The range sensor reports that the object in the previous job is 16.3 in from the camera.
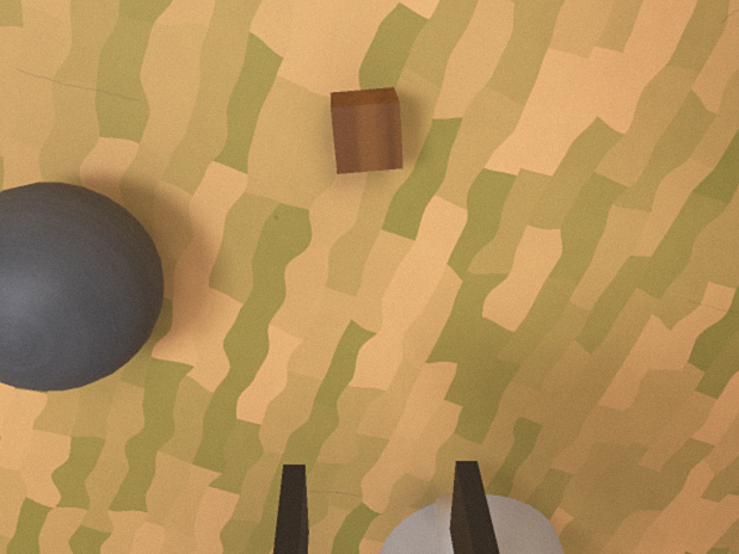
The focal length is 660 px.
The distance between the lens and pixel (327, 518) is 10.6 in.
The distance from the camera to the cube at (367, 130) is 7 in.
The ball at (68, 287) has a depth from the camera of 6.2 in.
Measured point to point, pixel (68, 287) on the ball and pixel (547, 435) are 7.1 in apart.
